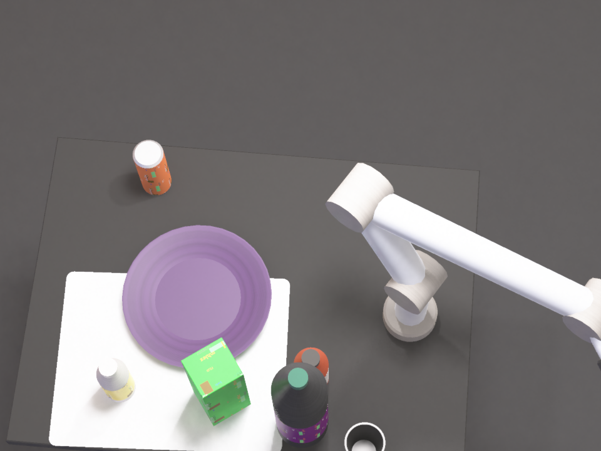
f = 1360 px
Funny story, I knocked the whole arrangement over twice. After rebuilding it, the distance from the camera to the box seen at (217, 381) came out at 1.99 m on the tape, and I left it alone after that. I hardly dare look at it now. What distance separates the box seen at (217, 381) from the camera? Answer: 1.99 m.
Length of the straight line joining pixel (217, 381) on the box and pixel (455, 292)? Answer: 0.46 m.
